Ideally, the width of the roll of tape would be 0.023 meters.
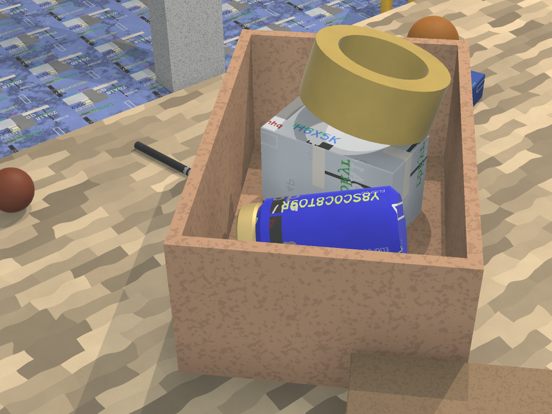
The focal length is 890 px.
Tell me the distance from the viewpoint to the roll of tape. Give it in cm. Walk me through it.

Real size ≈ 11.0 cm
Opposite edges: (307, 61), (438, 109)
Size in the image = √((438 − 307)² + (109 − 61)²) = 140 px
Distance = focal length × real size / size in the image = 890 × 11.0 / 140 = 69.9 cm
